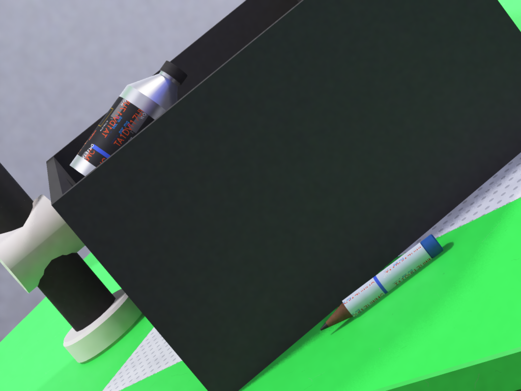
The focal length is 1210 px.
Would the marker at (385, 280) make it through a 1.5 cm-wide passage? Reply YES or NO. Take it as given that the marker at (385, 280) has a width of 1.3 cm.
YES.

